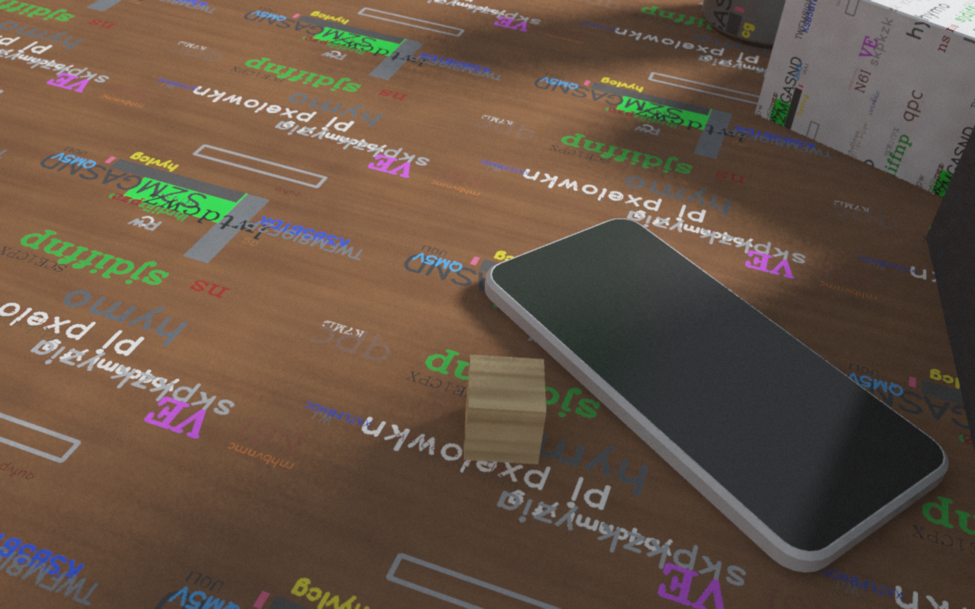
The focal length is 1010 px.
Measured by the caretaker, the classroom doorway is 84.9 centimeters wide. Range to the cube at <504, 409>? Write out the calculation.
Physical span ≈ 2.2 cm
Edge pixels: (466, 407), (545, 411)
Span in pixels = √((545 − 466)² + (411 − 407)²) = 79 px
Distance from the camera = focal length × physical span / span in pixels = 1010 × 2.2 / 79 = 28.1 cm
